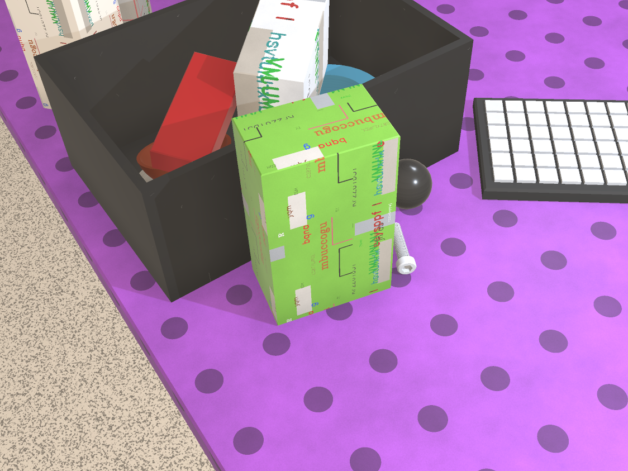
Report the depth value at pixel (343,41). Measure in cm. 79.2 cm.
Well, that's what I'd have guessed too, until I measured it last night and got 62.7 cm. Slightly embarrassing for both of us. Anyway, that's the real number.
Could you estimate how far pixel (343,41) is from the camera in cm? 62.7 cm.
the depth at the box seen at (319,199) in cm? 40.6 cm.
